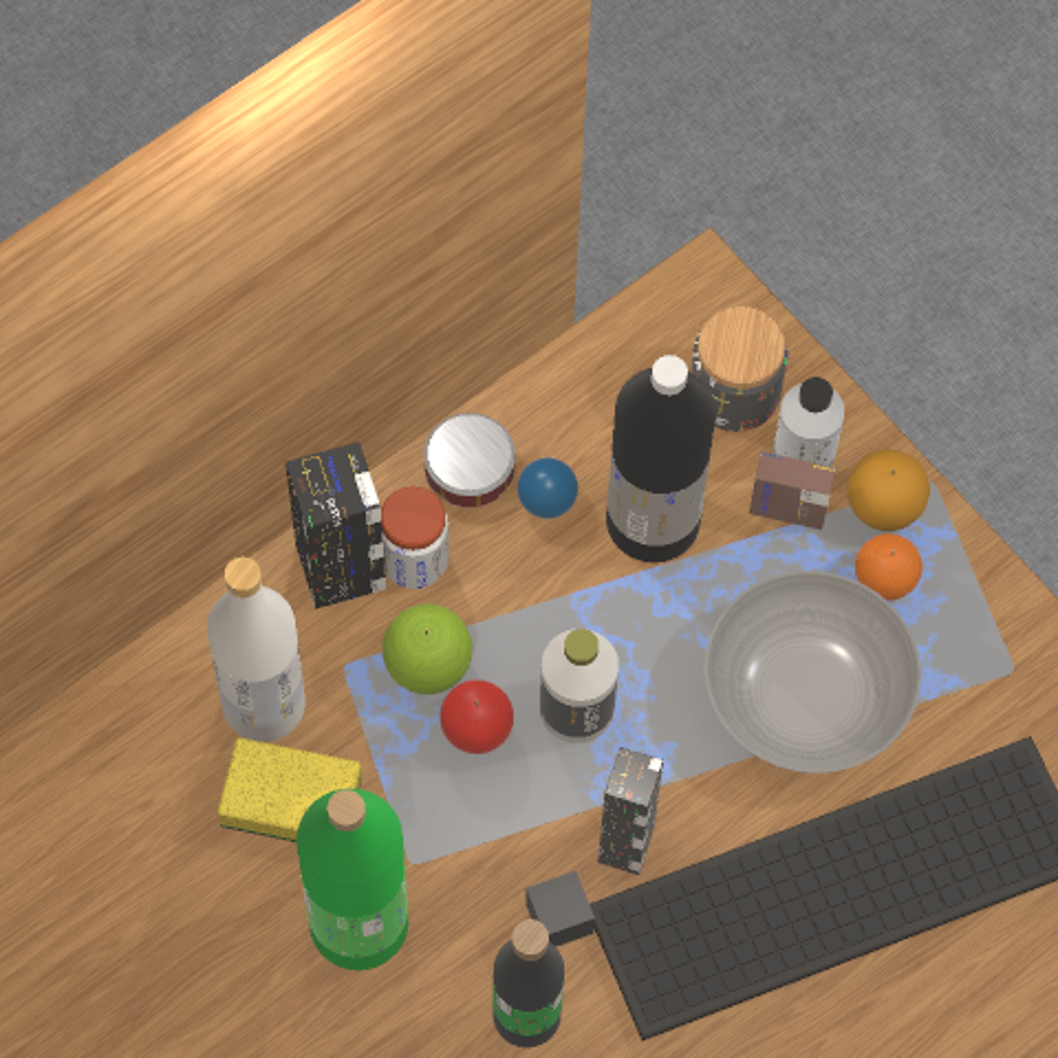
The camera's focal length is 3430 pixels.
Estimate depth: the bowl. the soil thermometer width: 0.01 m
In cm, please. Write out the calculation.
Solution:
Physical size ≈ 19.1 cm
Endpoints: (739, 598), (888, 746)
Size in pixels = √((888 − 739)² + (746 − 598)²) = 210 px
Depth = focal length × physical size / size in pixels = 3430 × 19.1 / 210 = 312.0 cm
